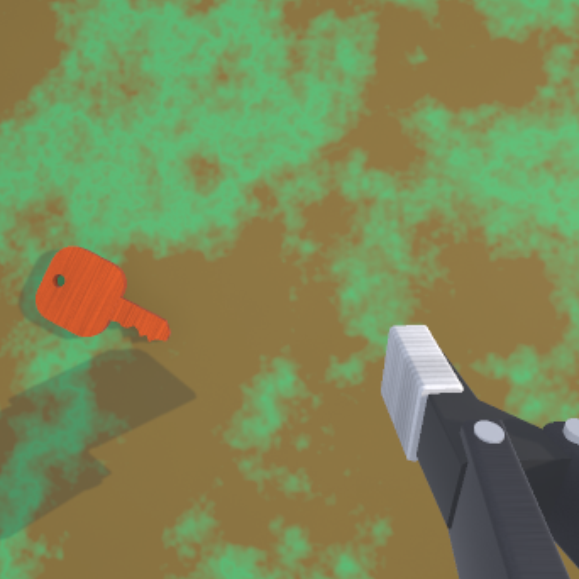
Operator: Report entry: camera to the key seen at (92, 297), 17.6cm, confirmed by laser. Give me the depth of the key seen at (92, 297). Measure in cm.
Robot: 17.6cm
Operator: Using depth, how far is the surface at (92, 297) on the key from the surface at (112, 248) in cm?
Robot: about 1.8cm
